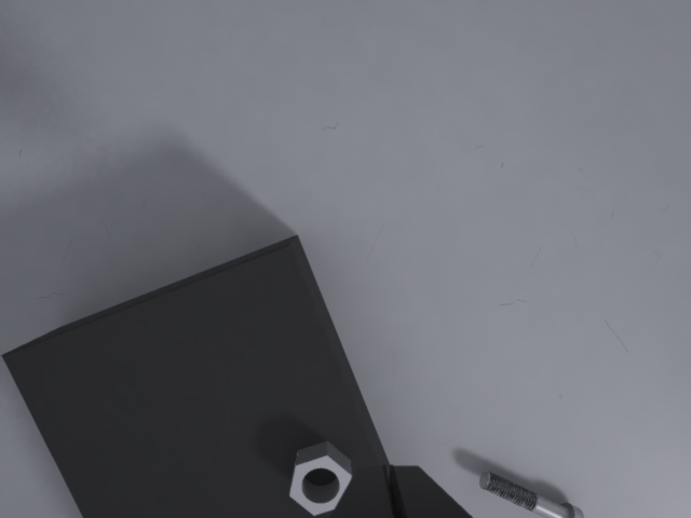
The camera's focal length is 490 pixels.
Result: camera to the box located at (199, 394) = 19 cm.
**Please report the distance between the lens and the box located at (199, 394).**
19 cm

